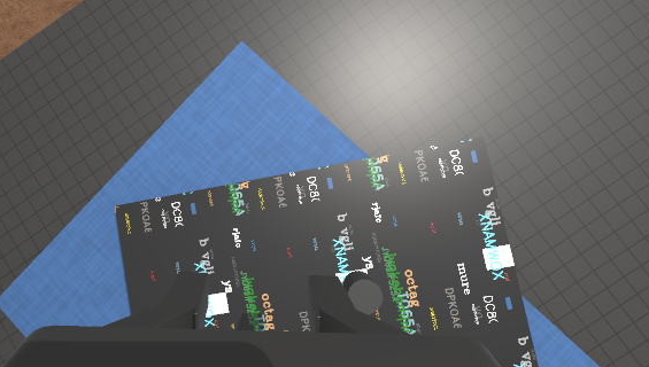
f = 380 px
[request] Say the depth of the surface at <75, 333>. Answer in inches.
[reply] It's 2.7 in away.
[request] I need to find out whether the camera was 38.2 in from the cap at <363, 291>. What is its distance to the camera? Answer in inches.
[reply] 8.1 in or so.
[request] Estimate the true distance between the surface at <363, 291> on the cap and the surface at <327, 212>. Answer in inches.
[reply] It comes to 1.8 in.
